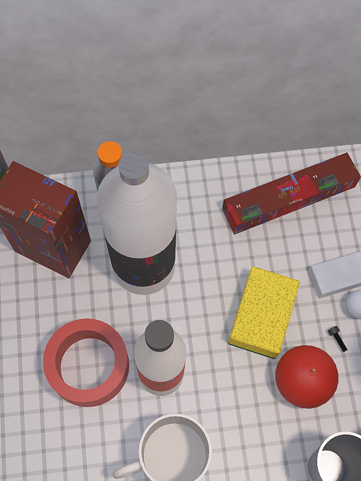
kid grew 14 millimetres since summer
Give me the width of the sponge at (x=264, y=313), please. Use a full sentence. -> The physical width of the sponge at (x=264, y=313) comes out to 68 millimetres.
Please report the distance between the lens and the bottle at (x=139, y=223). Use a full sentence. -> Seen from the camera, the bottle at (x=139, y=223) lies at a depth of 739 millimetres.
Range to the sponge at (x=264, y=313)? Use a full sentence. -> The z-distance from the camera to the sponge at (x=264, y=313) is 918 millimetres.
